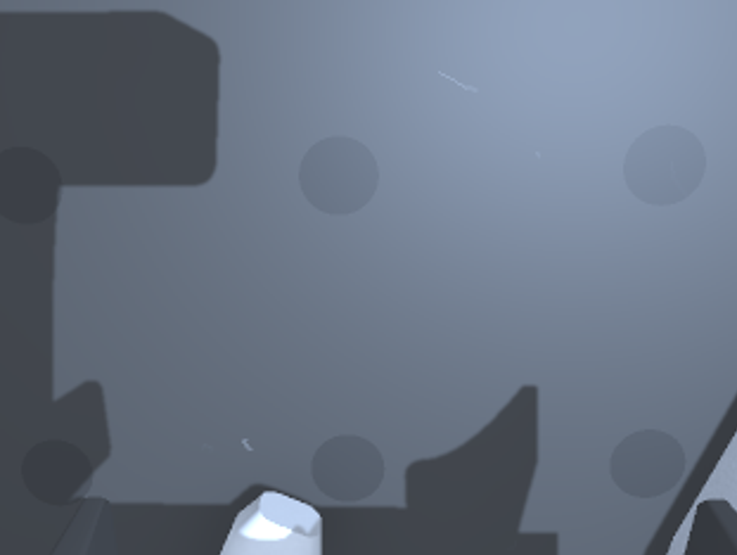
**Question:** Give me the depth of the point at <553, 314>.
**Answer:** ~136 mm

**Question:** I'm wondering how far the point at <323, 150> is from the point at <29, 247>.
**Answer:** ~55 mm

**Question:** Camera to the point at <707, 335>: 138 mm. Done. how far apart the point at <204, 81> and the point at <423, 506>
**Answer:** ~87 mm

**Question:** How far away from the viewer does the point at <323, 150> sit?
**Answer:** ~127 mm

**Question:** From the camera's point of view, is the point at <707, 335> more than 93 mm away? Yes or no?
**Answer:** yes

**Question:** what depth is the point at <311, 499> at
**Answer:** ~145 mm

